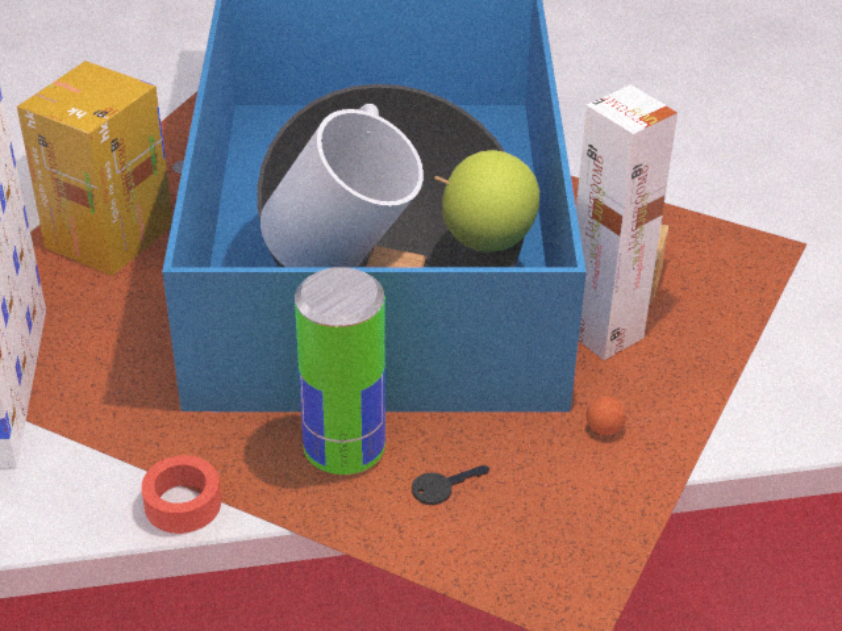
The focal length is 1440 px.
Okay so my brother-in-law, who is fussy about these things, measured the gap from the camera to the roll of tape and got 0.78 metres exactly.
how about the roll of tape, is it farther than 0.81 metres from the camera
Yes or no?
No.
